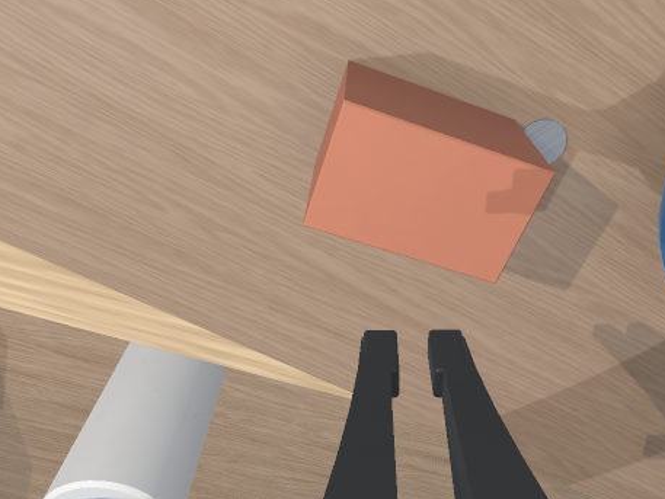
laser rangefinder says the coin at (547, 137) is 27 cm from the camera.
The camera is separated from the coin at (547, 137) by 27 cm.
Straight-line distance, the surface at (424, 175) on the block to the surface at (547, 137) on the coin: 9 cm.
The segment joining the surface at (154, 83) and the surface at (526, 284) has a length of 21 cm.
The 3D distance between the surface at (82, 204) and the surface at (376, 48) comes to 17 cm.
